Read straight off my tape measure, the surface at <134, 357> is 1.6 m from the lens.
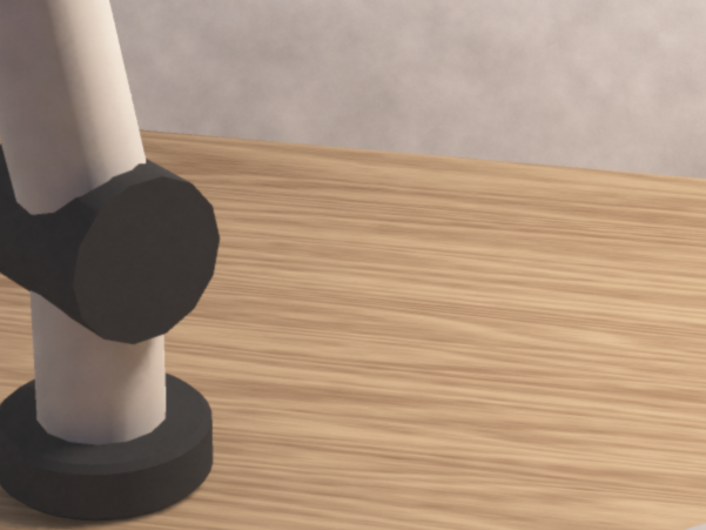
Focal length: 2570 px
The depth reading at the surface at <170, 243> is 1.56 m.
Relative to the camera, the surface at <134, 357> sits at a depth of 1.6 m.
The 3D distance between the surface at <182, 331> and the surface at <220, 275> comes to 0.09 m.
